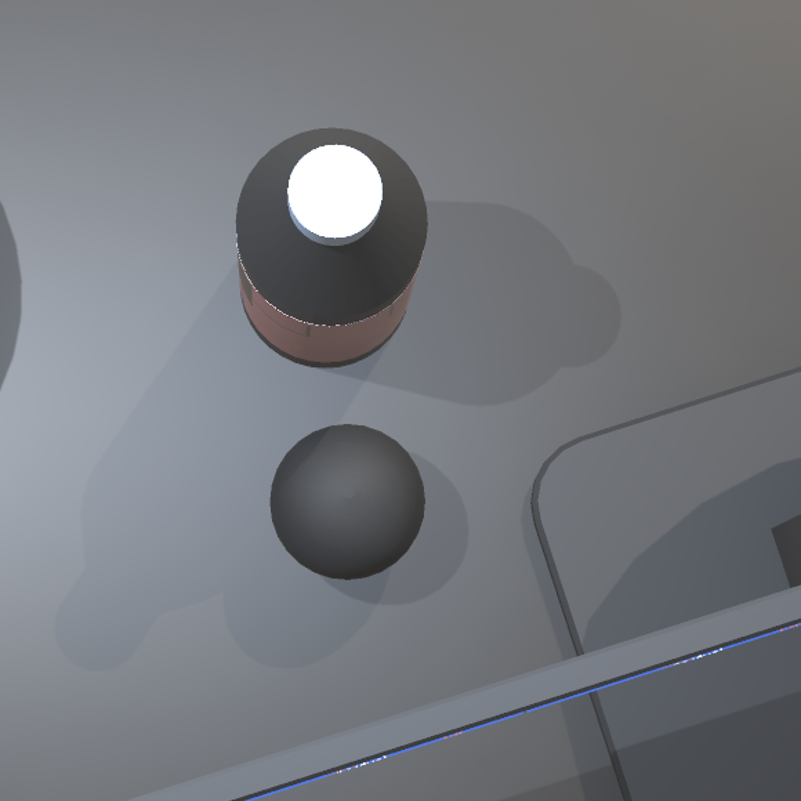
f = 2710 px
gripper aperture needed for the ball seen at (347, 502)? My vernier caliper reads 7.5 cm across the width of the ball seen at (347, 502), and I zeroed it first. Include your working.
True span = 7.5 cm (from the question)
No estimate is needed, so the answer is 7.5 cm.
